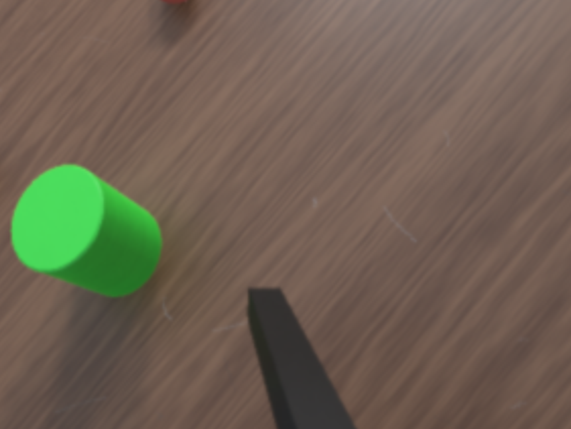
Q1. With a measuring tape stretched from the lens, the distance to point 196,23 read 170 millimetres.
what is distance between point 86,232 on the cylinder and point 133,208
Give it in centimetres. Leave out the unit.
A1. 2.1

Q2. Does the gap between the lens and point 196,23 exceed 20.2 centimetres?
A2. no

